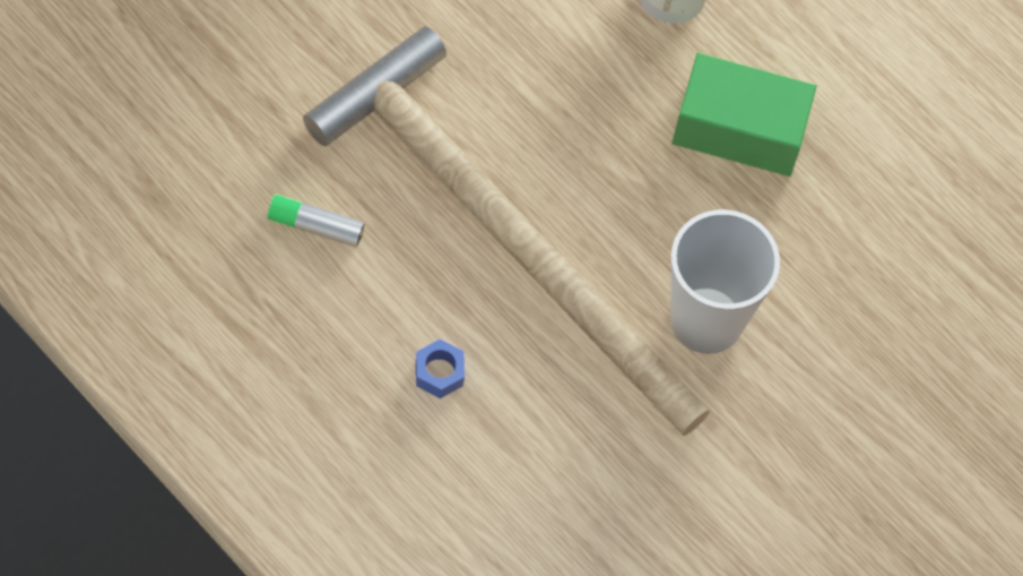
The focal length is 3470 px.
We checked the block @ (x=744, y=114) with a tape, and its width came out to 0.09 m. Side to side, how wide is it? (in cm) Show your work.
True size = 9.0 cm, as given
There's nothing to calculate: the width is 9.0 cm.
